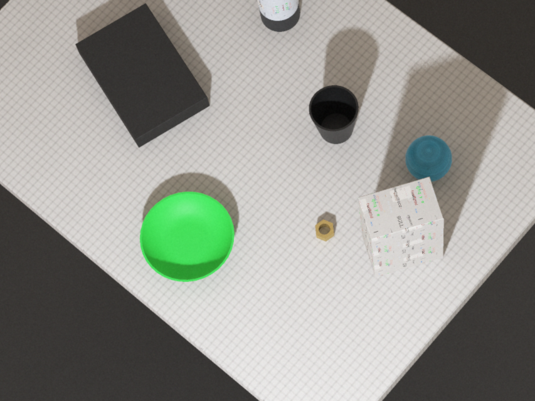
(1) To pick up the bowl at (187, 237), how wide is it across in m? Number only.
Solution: 0.13
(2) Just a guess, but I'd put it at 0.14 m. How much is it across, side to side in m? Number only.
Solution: 0.13
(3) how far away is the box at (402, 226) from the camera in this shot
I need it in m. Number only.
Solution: 2.54
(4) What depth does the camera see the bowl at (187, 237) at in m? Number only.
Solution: 2.74
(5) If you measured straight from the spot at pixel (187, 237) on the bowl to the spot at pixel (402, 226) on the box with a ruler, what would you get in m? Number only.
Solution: 0.36
